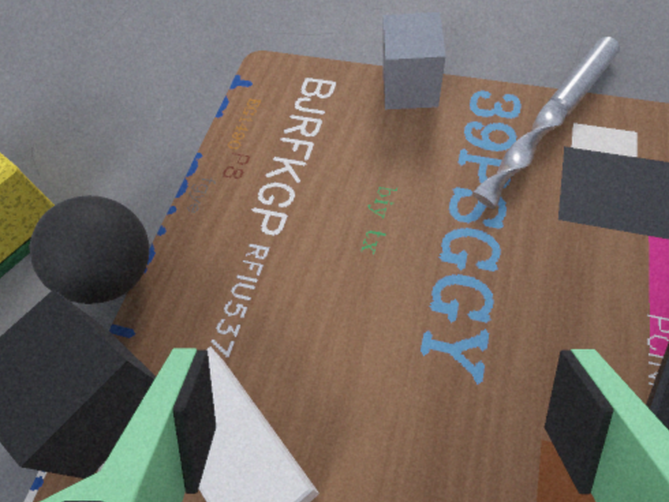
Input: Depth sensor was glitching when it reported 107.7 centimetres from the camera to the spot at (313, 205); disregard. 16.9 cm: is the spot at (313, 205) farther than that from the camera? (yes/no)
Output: yes
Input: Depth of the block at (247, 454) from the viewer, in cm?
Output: 16.3 cm
